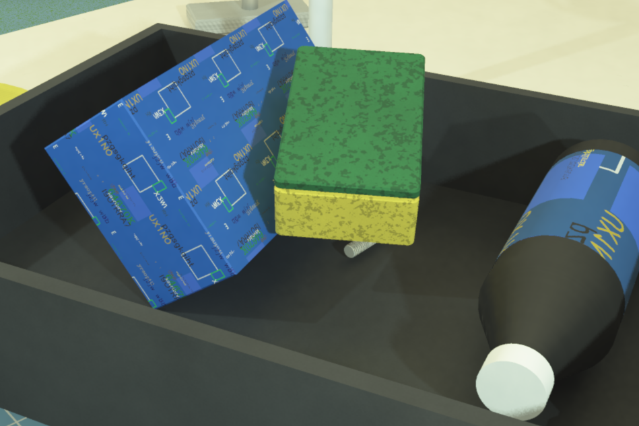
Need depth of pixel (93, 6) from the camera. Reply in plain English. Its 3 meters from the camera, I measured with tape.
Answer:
It's 3 meters, as stated.
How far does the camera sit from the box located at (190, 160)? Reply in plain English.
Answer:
It's 0.476 meters away.
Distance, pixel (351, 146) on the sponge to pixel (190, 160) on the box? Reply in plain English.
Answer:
It comes to 0.078 meters.
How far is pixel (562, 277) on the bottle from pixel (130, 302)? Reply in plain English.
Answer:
0.185 meters
